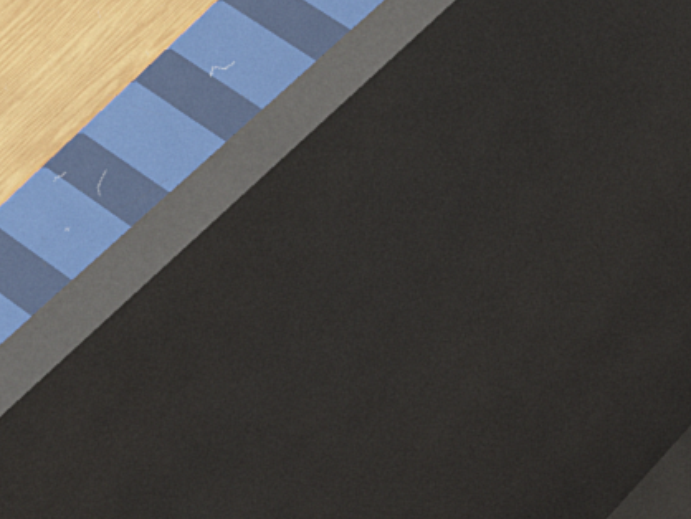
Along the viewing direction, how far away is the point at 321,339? About 0.245 m
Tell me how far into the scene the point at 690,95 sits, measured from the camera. About 0.301 m
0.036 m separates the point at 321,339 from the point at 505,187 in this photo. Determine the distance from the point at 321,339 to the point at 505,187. 0.036 m
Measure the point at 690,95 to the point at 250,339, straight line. About 0.105 m
